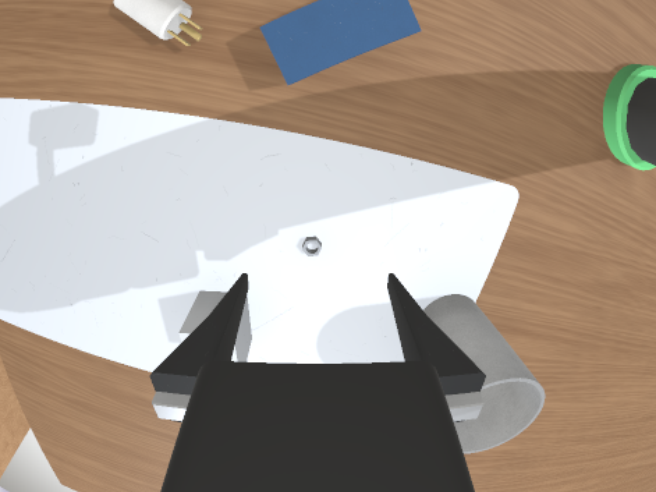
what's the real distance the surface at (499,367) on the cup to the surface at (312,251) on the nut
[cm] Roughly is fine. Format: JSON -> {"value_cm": 16}
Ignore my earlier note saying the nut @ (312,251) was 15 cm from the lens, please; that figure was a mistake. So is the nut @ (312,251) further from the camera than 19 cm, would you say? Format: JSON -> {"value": true}
